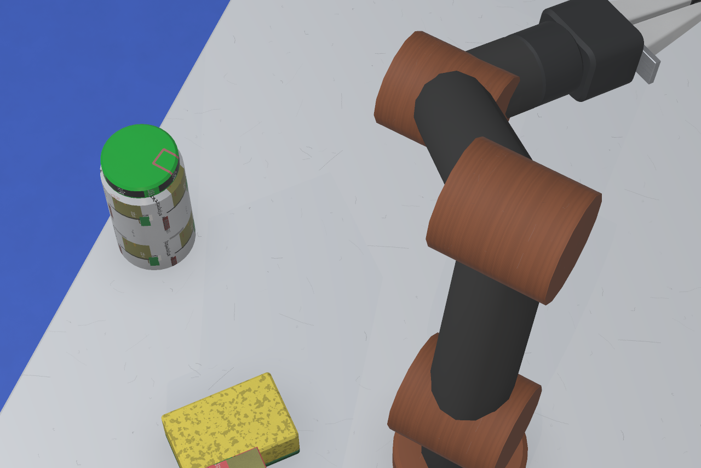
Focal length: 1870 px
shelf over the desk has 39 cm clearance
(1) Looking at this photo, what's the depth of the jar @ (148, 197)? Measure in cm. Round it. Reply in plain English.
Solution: The jar @ (148, 197) has a depth from the camera of 144 cm.
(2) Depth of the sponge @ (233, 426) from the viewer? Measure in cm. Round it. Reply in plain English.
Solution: The depth of the sponge @ (233, 426) is 144 cm.
